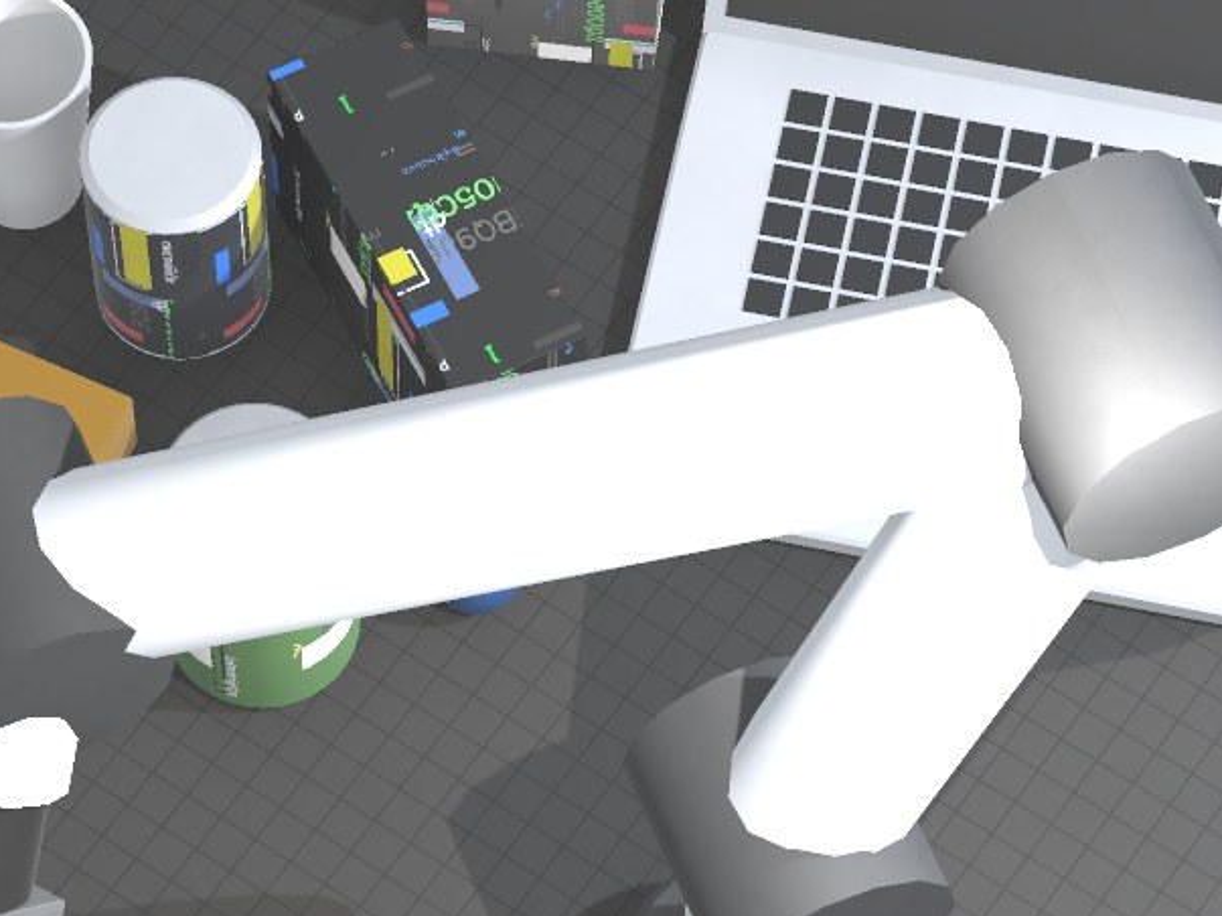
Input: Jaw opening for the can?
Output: roughly 0.07 m
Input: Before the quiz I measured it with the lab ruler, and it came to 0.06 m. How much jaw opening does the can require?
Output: 0.06 m
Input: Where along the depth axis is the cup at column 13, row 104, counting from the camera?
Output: roughly 1.89 m
